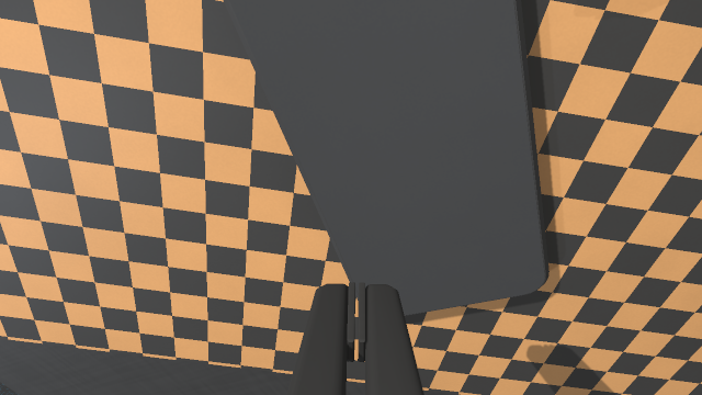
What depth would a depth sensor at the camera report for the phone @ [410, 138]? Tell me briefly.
5.5 inches, roughly.
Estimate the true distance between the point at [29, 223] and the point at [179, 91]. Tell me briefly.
3.2 inches or so.
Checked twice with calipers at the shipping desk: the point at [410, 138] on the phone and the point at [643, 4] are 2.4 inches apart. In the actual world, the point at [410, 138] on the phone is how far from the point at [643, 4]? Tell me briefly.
Straight line: 2.4 inches.
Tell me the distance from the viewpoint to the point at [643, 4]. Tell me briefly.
Depth: 4.5 inches.
